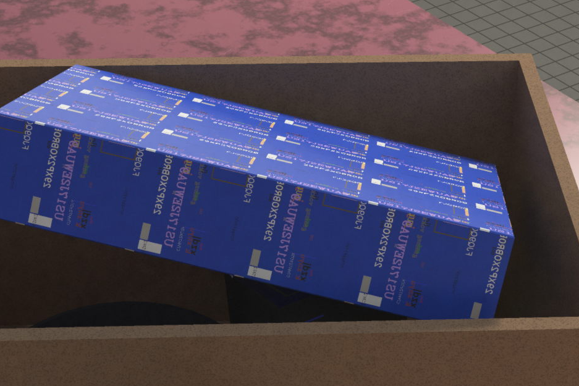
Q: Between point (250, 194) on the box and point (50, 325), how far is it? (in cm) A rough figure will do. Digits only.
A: 28
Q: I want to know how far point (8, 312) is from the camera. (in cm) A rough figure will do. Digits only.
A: 114
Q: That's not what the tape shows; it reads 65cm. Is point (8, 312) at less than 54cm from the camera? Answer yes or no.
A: No.
